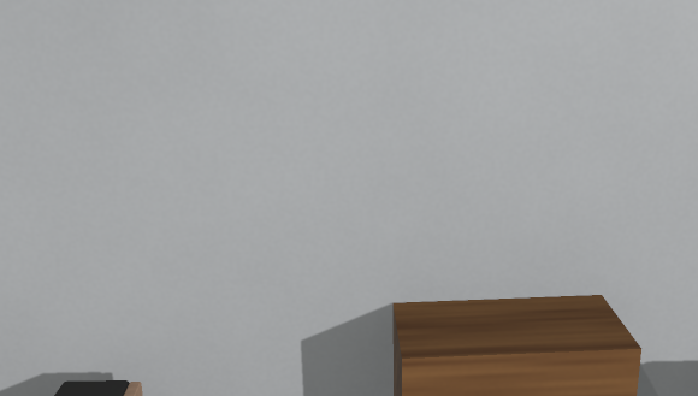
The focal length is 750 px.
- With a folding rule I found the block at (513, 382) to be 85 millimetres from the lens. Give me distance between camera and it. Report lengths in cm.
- The range from the camera to the block at (513, 382) is 8.5 cm.
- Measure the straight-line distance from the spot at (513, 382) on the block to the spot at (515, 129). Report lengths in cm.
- Straight-line distance, the spot at (513, 382) on the block to the spot at (515, 129): 2.9 cm.
